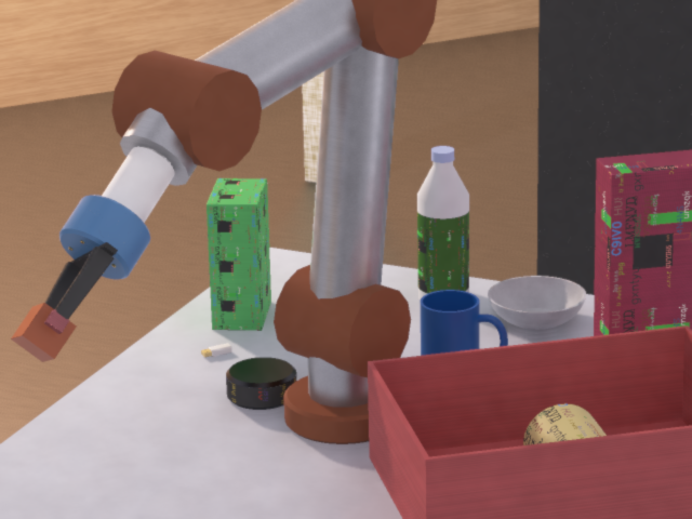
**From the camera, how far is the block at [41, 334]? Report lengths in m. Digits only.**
2.49

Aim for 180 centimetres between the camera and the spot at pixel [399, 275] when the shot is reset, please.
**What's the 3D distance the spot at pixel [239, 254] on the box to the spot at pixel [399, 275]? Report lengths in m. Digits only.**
0.29

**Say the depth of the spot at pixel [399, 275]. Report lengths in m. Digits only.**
3.34

